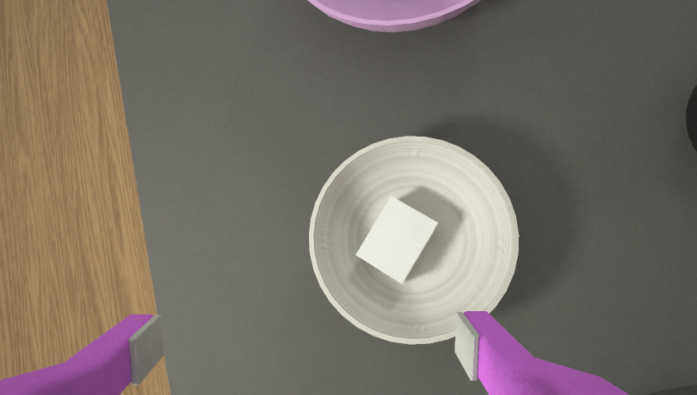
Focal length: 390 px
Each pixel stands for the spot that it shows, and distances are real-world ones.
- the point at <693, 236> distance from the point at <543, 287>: 91 mm
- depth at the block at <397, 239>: 245 mm
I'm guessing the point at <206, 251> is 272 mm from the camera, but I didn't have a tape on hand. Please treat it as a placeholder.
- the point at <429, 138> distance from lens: 241 mm
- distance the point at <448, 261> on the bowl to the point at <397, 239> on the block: 39 mm
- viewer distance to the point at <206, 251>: 294 mm
